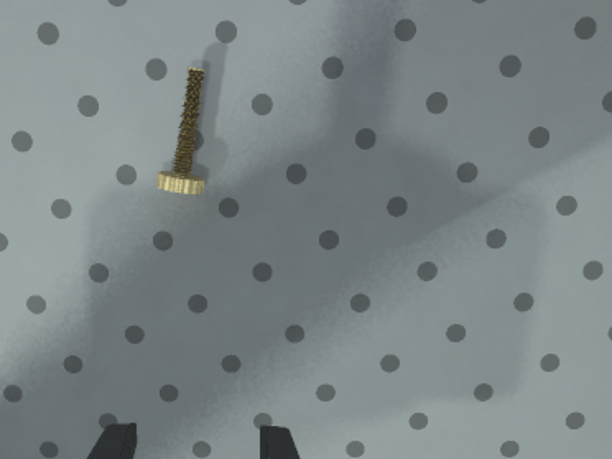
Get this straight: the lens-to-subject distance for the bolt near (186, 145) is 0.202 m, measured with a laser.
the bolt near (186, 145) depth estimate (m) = 0.202
